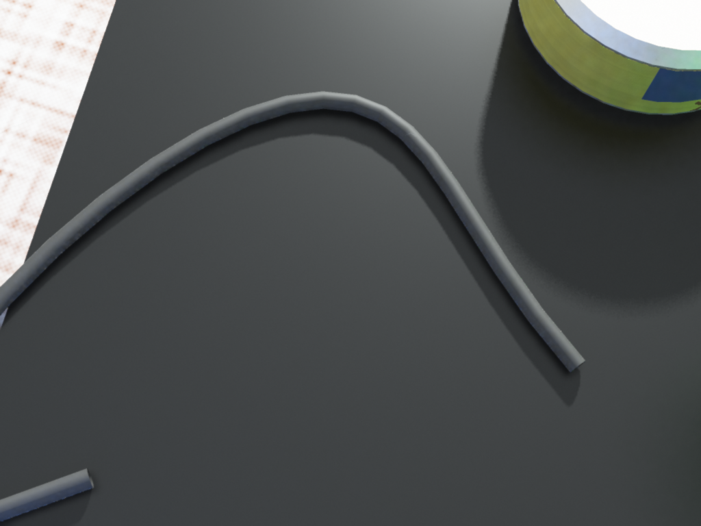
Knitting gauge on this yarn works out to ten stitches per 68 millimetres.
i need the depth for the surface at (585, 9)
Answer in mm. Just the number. 317
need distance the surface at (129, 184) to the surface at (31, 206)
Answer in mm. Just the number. 31
